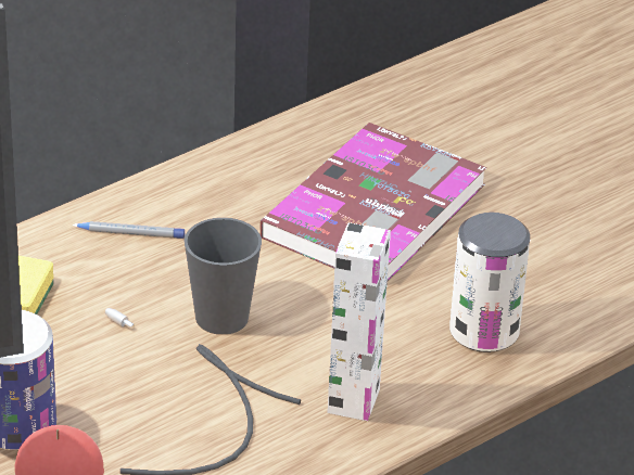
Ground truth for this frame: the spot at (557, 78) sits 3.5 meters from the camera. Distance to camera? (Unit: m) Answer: 3.5 meters.
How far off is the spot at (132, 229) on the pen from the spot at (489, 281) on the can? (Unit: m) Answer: Approx. 0.51 meters.
